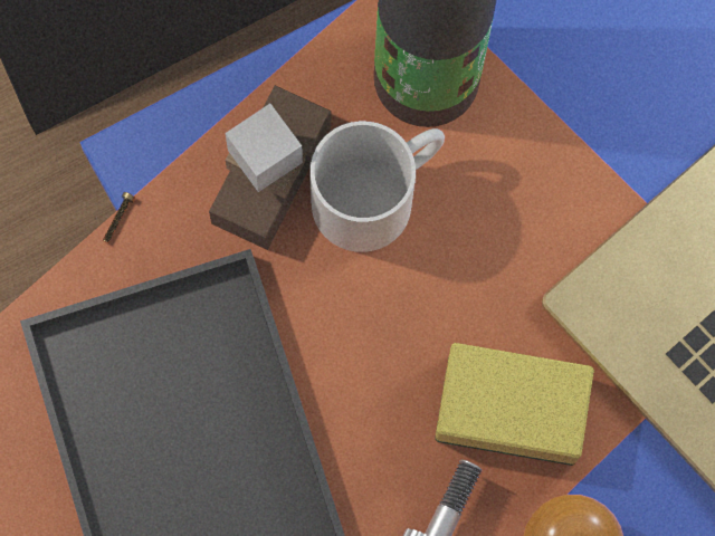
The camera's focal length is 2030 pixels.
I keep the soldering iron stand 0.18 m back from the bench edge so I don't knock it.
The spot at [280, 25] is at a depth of 2.36 m.
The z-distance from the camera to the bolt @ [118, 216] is 1.63 m.
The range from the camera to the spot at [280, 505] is 1.58 m.
